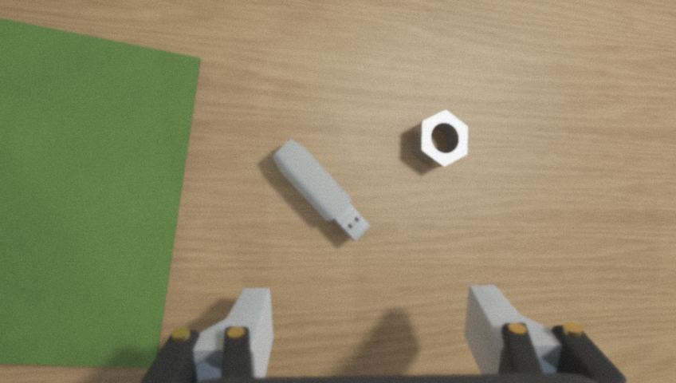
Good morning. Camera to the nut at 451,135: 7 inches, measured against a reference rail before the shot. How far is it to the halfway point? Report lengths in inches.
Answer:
3.5 inches.
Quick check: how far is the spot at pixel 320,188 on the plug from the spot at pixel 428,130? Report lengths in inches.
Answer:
2 inches.
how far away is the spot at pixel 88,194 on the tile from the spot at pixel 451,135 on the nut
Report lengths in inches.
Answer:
5.3 inches.
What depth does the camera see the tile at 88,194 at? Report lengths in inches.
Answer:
5.6 inches.
